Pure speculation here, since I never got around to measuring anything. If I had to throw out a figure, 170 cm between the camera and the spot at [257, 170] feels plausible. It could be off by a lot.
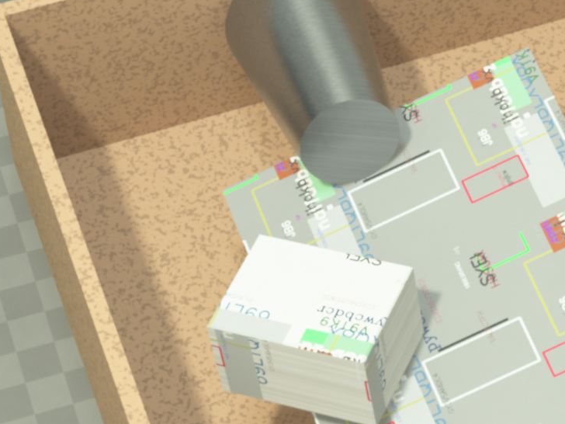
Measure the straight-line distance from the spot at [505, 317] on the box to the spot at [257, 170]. Straight line: 20.9 cm.
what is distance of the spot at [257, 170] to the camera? Maybe 133 cm.
